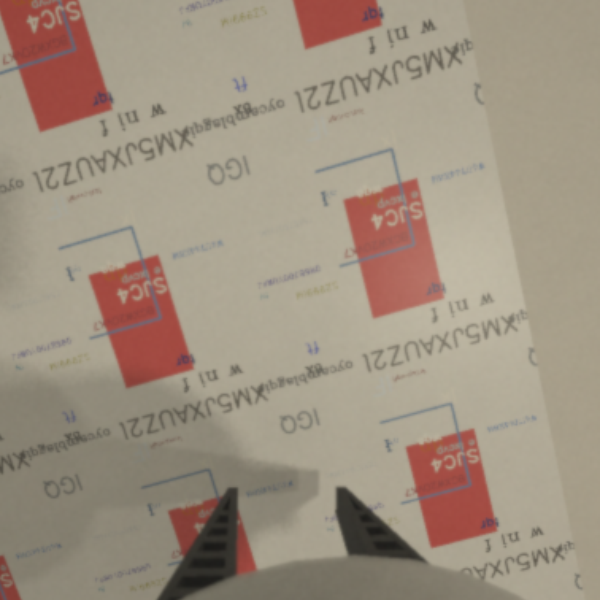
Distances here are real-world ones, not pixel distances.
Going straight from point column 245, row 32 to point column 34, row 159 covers 73 mm.
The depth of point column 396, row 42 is 140 mm.
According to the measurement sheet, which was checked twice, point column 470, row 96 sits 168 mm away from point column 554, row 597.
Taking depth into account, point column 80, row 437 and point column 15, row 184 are 82 mm apart.
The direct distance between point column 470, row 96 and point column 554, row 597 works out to 168 mm.
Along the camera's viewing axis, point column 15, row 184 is 130 mm out.
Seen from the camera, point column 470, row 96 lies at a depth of 143 mm.
